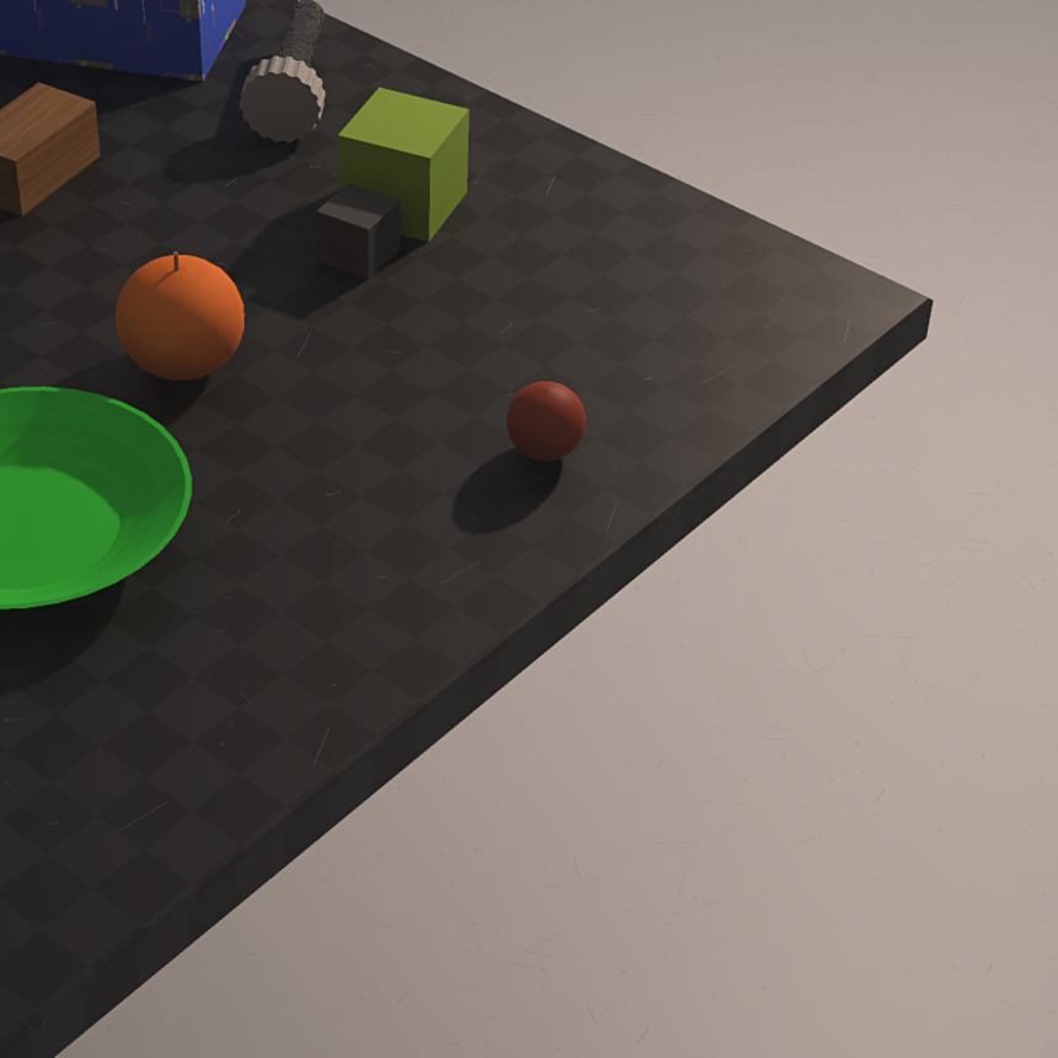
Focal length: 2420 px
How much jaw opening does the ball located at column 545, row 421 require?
around 3.9 cm
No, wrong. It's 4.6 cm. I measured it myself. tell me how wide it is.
4.6 cm
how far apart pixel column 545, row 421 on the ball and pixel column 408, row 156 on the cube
around 25.9 cm
